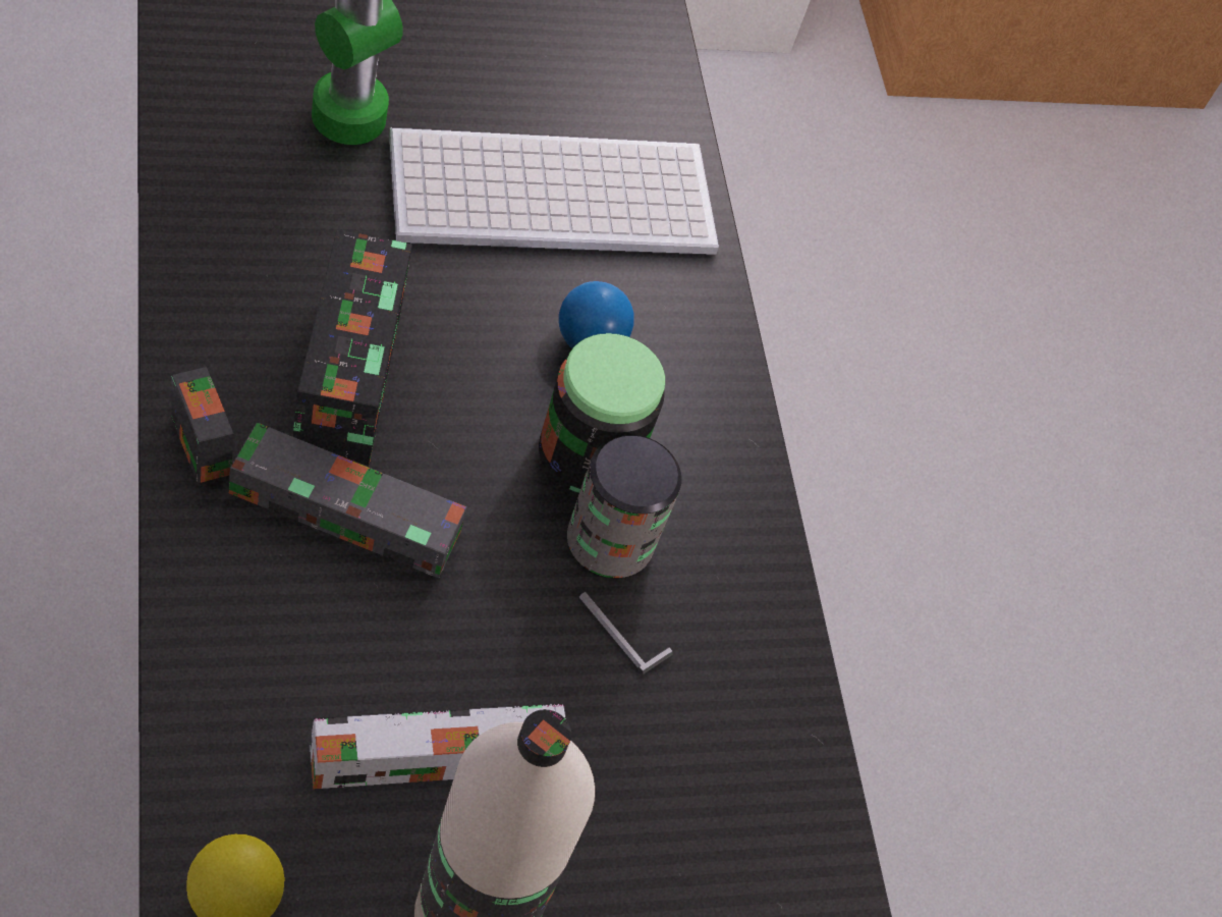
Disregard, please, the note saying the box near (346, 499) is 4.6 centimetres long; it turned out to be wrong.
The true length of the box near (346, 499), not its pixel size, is 18.7 centimetres.
